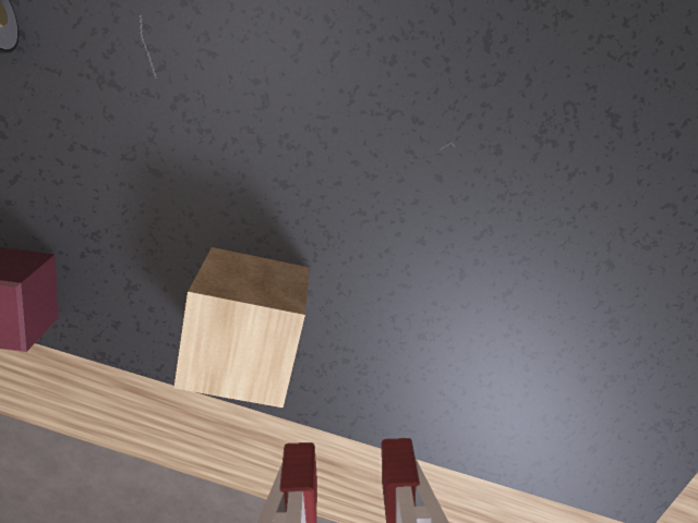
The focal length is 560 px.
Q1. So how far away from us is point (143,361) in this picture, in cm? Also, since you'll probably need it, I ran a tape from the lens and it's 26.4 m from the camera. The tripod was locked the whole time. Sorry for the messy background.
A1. It looks closer to 26.4 cm, so I'd double-check that 26.4 m.

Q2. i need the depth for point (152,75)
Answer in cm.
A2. 21.4 cm

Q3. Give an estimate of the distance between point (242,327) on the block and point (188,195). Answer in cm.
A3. 6.3 cm

